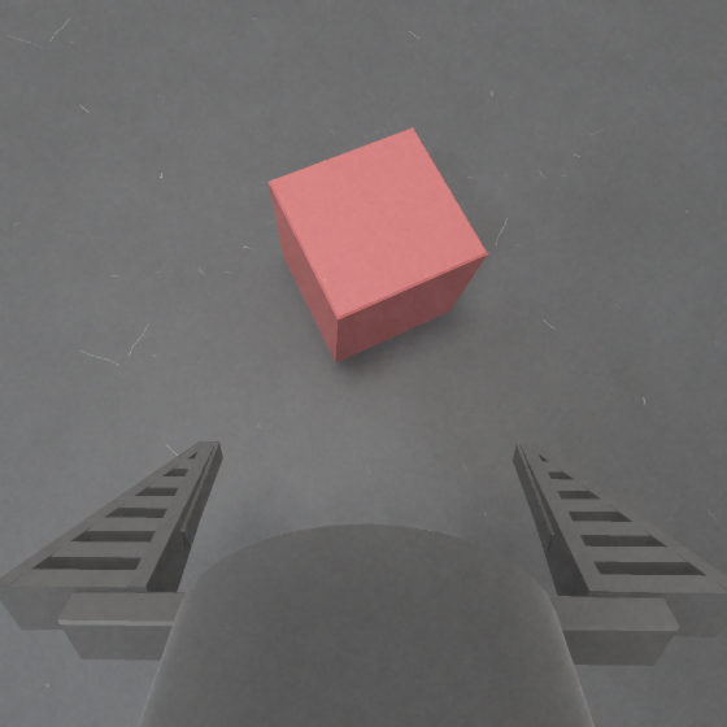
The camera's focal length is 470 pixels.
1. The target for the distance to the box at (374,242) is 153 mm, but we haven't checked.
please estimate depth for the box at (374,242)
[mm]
around 176 mm
